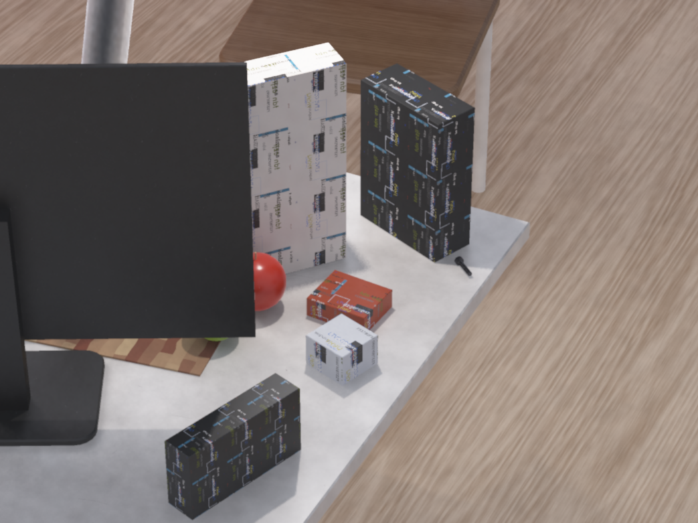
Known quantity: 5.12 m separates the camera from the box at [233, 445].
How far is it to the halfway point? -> 2.56 m
